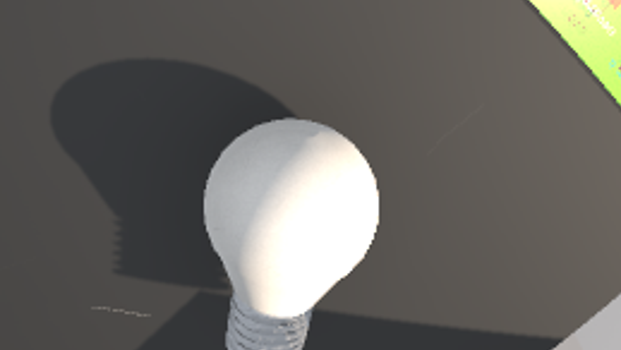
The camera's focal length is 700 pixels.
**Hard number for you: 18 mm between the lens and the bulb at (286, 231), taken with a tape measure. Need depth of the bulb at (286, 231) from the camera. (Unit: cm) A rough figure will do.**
Roughly 18 centimeters. The 18 mm figure must have the wrong number or unit.

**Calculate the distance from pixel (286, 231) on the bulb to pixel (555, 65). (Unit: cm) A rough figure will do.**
10 centimeters

